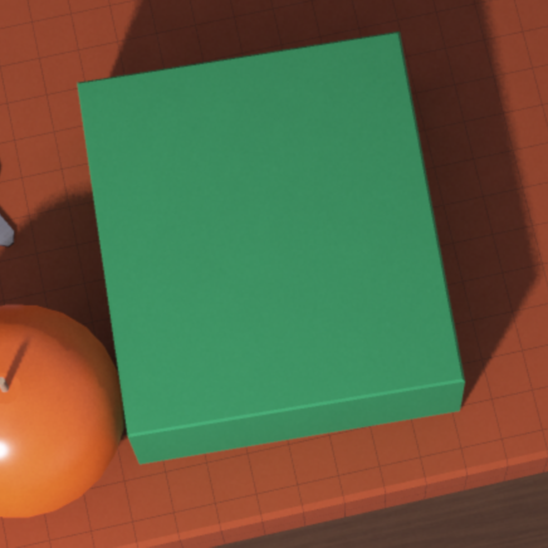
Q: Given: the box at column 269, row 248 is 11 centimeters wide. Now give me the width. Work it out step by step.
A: True size ≈ 11.0 cm (given)
There's nothing to calculate: the width is 11.0 cm.
